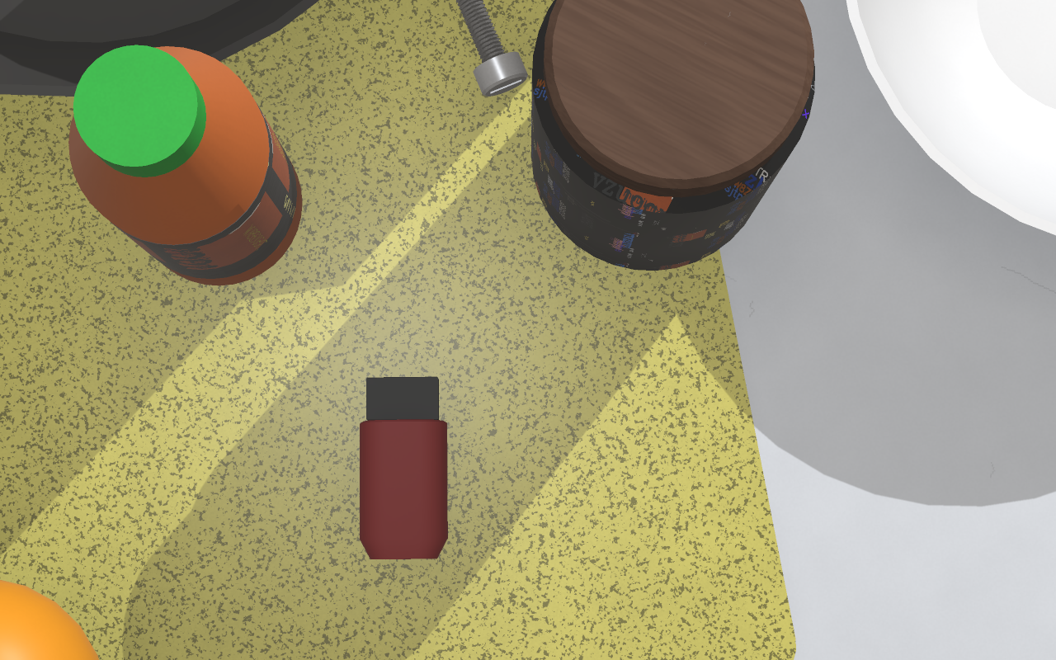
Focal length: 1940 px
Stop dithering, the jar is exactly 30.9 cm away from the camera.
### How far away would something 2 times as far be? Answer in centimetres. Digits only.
61.8

